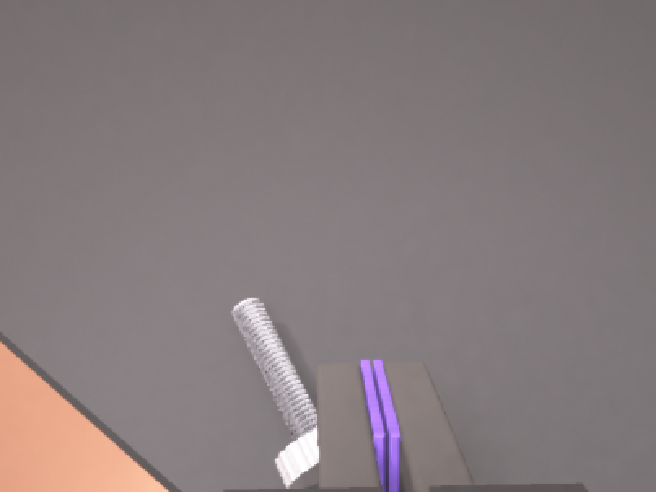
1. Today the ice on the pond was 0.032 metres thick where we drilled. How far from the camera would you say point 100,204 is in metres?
0.212 metres.
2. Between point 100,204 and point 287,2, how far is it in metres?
0.089 metres.
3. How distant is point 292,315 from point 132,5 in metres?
0.126 metres.
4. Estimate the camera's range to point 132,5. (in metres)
0.247 metres.
